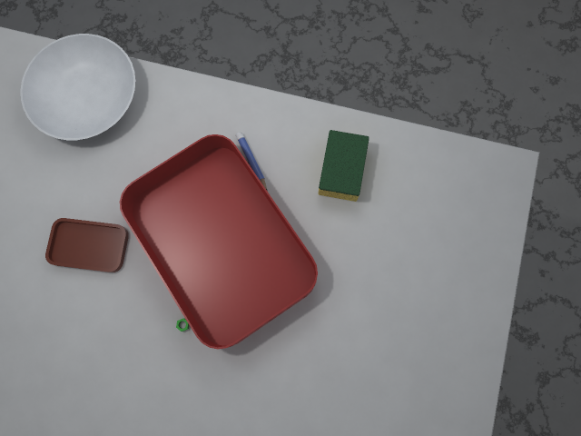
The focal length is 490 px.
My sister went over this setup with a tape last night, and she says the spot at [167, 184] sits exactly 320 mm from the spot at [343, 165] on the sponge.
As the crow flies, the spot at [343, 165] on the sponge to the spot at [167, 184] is 320 mm.
